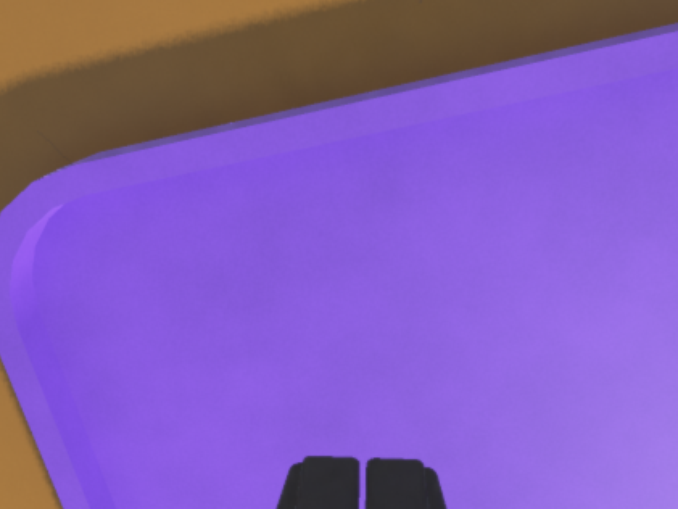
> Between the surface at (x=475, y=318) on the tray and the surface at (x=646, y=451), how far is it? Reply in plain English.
The vector from the surface at (x=475, y=318) on the tray to the surface at (x=646, y=451) has a length of 2.4 inches.
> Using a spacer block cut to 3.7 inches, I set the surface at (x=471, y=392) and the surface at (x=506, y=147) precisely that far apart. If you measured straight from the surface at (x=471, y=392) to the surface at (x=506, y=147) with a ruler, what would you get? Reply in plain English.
A string stretched from the surface at (x=471, y=392) to the surface at (x=506, y=147) would measure 3.7 inches.
